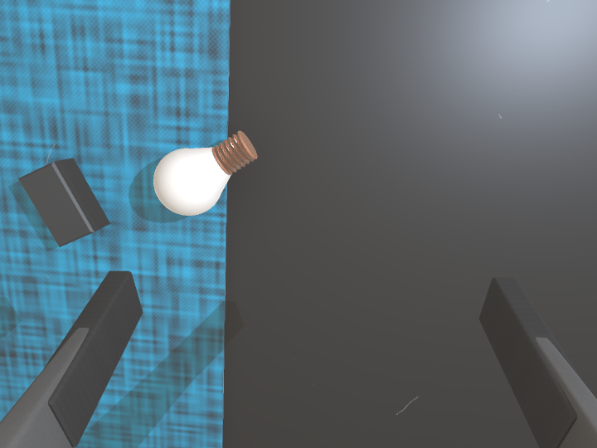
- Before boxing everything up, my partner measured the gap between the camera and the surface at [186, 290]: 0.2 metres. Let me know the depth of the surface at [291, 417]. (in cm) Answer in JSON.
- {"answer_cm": 21.9}
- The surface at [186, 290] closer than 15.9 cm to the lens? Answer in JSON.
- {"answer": false}
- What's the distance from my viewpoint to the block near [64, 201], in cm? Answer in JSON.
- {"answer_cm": 17.4}
